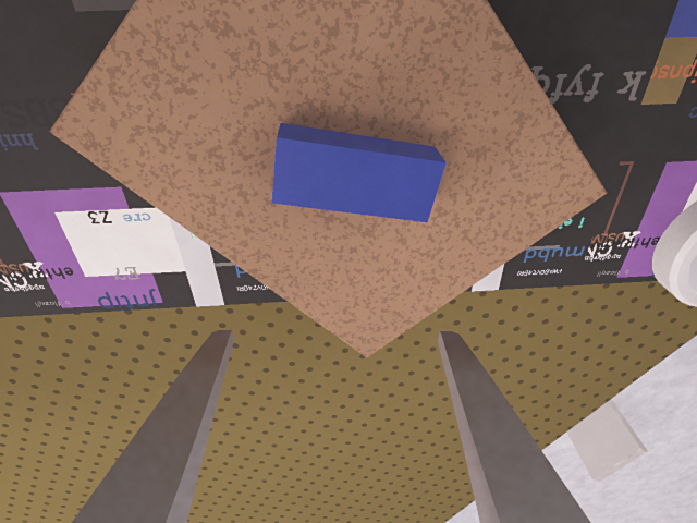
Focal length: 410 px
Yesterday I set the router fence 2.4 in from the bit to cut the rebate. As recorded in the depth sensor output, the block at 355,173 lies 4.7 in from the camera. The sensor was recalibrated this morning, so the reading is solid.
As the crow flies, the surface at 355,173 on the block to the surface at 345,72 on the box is 1.1 in.
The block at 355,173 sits 4.7 in from the camera.
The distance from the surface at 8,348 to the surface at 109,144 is 7 in.
